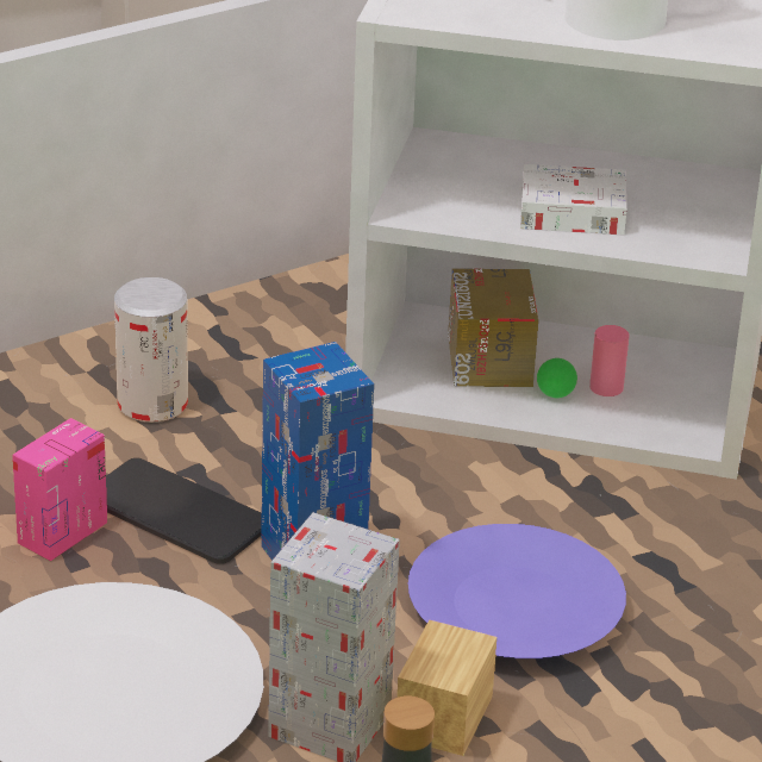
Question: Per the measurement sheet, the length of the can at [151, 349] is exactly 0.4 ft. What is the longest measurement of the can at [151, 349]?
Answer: 0.4 ft

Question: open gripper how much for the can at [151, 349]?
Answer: ~0.2 ft

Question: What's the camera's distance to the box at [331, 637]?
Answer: ~5.4 ft

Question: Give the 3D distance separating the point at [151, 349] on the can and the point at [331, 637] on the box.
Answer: ~1.4 ft

